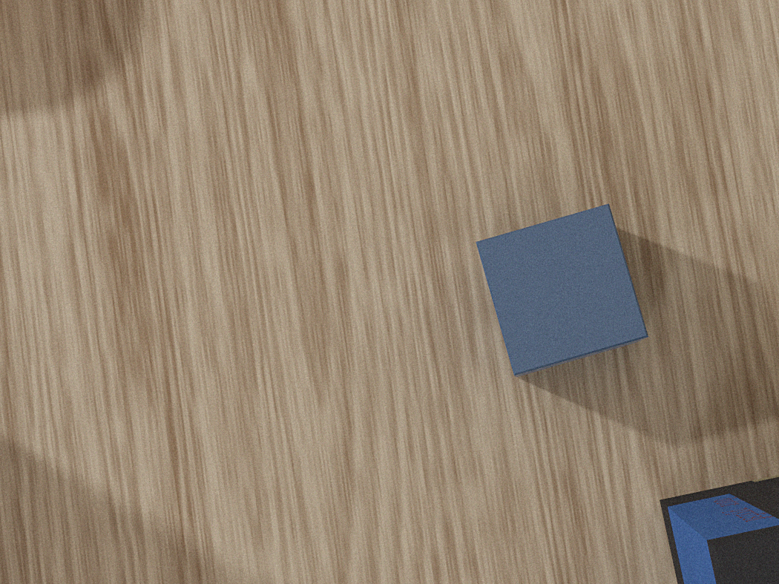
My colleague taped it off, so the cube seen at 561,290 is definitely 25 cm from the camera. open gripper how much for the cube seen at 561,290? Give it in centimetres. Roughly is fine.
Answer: 3 cm
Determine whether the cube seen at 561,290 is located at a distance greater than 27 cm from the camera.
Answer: no
